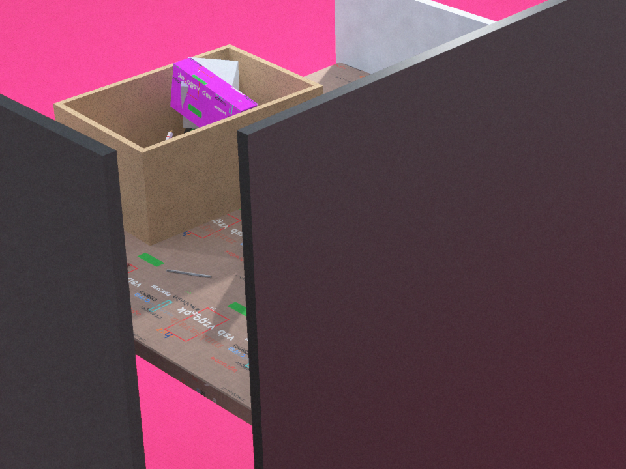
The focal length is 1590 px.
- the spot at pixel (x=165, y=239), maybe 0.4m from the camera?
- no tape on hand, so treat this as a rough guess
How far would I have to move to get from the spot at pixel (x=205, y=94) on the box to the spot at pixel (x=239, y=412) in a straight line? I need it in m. around 0.7m
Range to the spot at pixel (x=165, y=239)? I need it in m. around 2.6m
